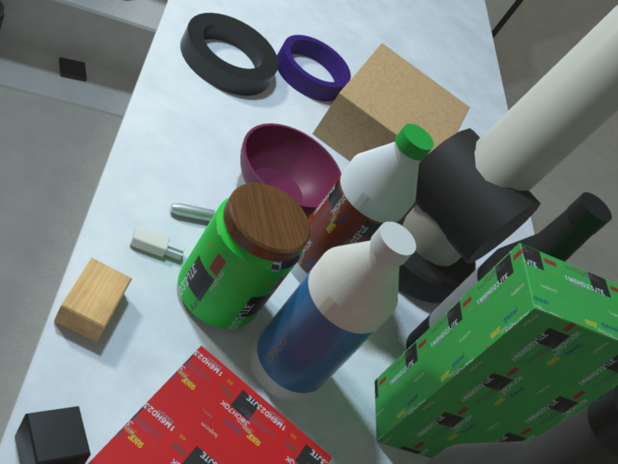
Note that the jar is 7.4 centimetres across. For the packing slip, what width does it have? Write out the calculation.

True size ~ 7.4 cm (as stated)
No estimate is needed, so the answer is 7.4 cm.
